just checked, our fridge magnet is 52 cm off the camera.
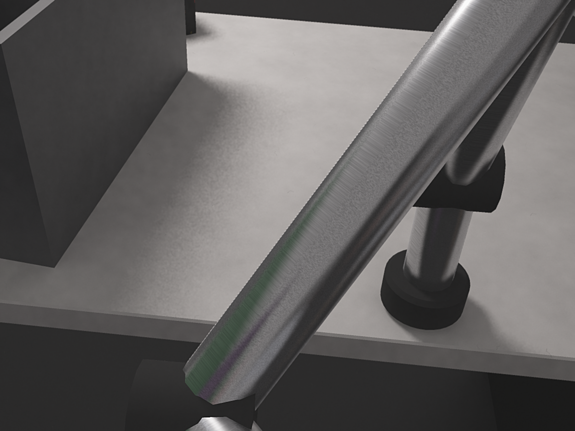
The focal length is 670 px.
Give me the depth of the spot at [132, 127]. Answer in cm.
About 75 cm
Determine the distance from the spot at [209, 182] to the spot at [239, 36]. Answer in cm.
About 36.8 cm
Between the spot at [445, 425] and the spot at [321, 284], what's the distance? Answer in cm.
About 118.4 cm
